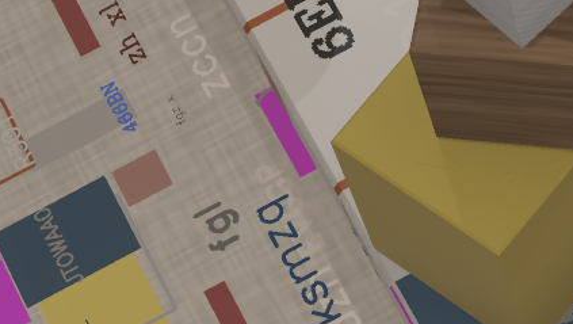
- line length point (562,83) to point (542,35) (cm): 1.4
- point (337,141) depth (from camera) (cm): 71.3
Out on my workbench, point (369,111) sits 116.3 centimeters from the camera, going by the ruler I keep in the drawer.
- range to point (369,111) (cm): 116.3
